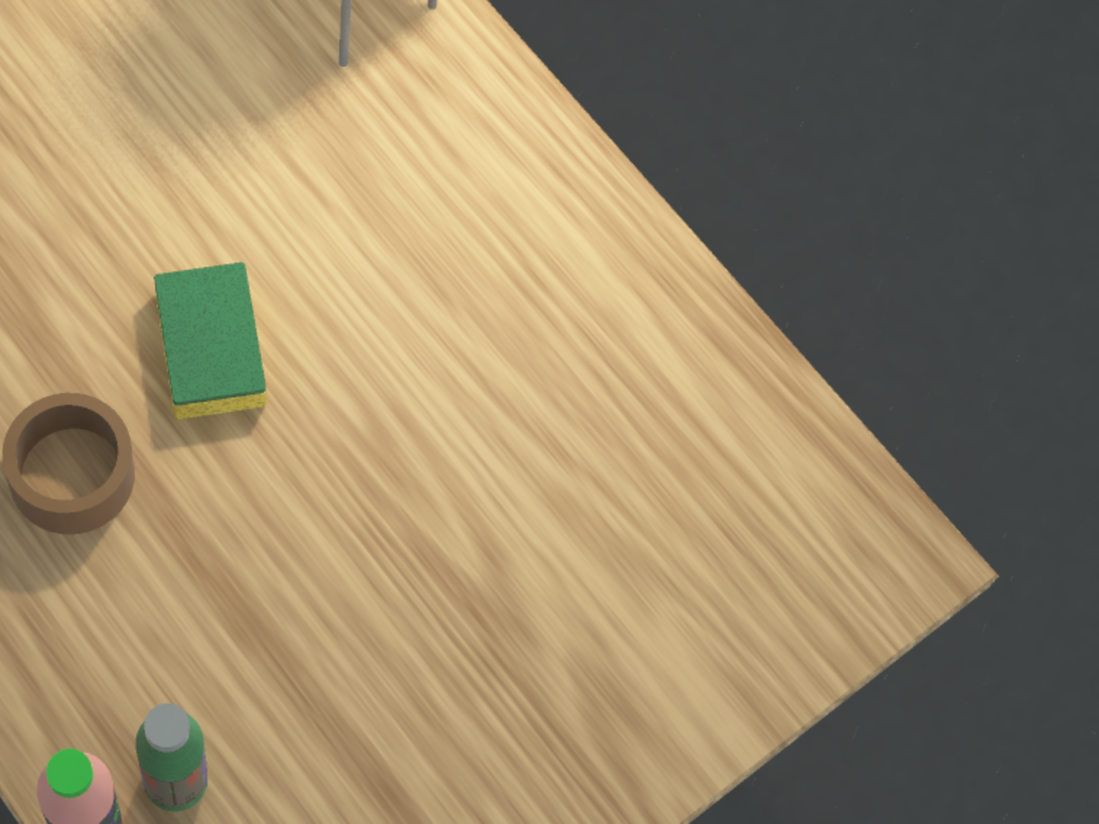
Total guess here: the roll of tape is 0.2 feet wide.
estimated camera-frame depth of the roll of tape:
6 feet
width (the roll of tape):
0.3 feet
